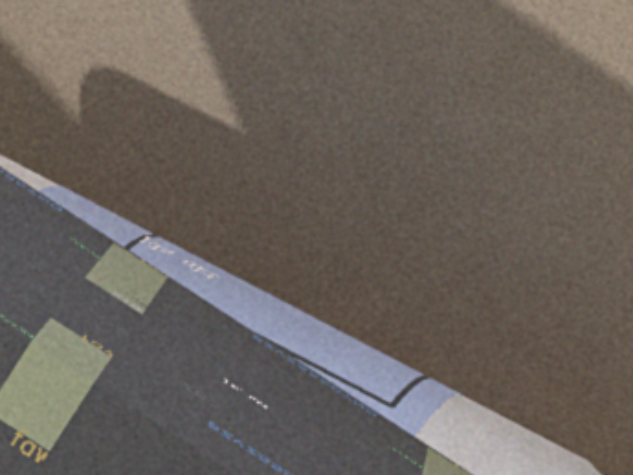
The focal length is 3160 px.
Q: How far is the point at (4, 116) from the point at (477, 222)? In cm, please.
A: About 10.5 cm apart.
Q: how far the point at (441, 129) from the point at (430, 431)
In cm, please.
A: I get 5.6 cm.
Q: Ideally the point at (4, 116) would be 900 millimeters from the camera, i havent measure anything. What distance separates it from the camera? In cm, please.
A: Looks like 59.2 cm.
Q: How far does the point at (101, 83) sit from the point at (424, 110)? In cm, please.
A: It comes to 7.4 cm.
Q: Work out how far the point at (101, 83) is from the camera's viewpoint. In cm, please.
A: 56.3 cm or so.
